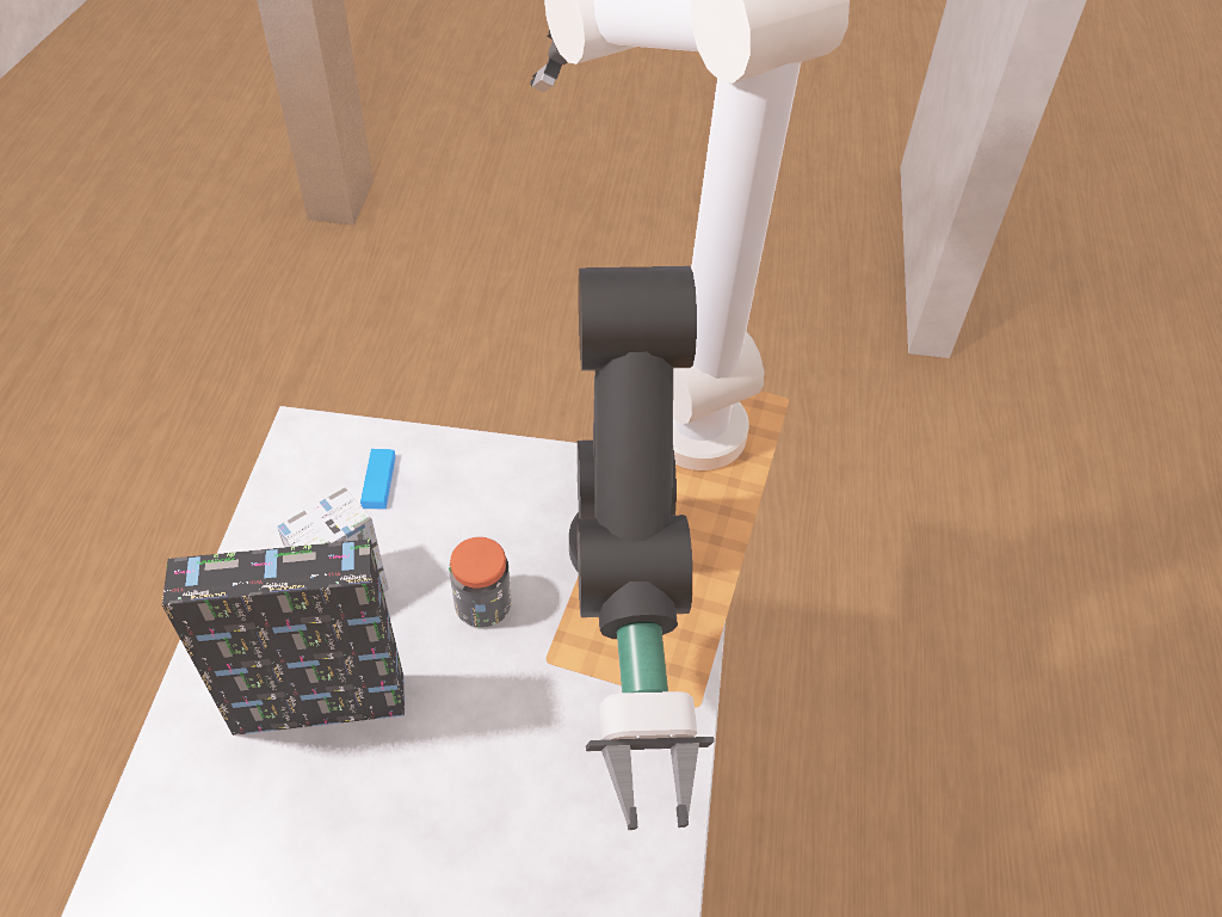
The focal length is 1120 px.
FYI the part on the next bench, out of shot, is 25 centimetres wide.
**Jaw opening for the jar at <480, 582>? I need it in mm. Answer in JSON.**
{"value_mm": 69}

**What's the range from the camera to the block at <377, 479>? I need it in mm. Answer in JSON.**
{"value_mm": 1546}

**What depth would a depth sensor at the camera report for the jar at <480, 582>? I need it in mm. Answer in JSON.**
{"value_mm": 1345}

